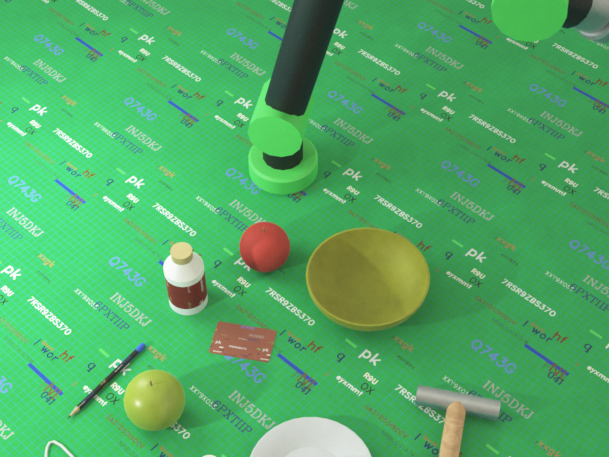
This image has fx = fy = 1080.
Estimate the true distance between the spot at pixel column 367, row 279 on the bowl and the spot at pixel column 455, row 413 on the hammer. 0.9 ft
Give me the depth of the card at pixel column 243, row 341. 5 ft
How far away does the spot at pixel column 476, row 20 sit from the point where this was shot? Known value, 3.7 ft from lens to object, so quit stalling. 3.7 ft
